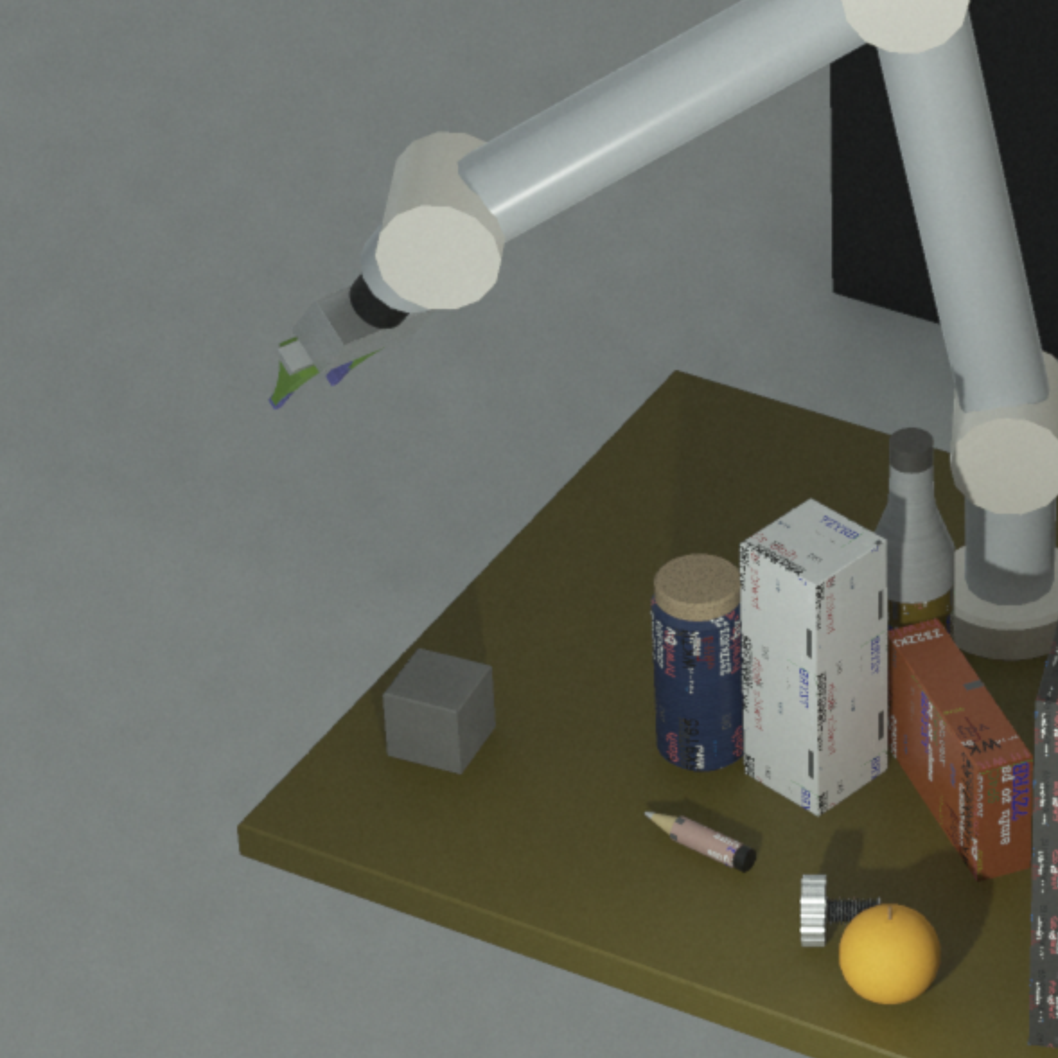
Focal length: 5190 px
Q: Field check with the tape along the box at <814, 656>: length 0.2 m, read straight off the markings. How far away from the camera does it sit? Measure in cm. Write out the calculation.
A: Actual size = 20.0 cm (your figure)
Opposite edges: (813, 500), (813, 812)
Size in the image = 812 − 500 = 312 px
Distance = focal length × actual size ÷ size in the image = 5190 × 20.0 ÷ 312 = 332.7 cm
